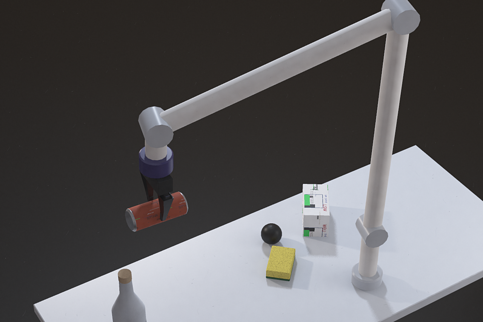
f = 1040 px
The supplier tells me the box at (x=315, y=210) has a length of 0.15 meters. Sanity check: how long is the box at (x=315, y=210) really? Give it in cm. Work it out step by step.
Real size = 15.0 cm, as given
Answer: 15.0 cm
